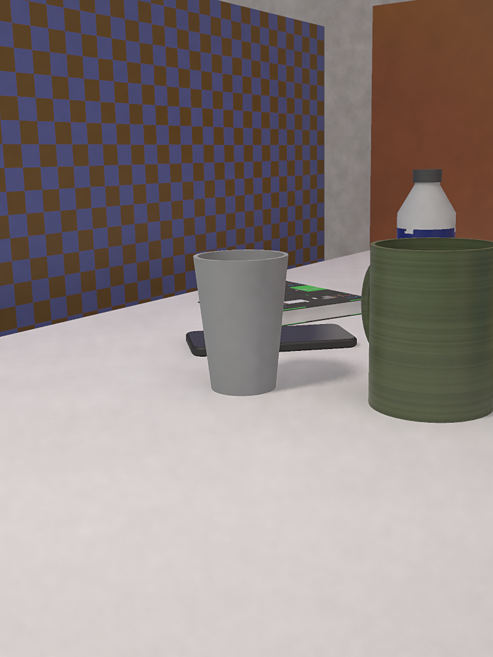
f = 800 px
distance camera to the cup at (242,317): 55 cm.
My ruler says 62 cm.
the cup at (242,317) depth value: 62 cm.
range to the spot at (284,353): 78 cm.
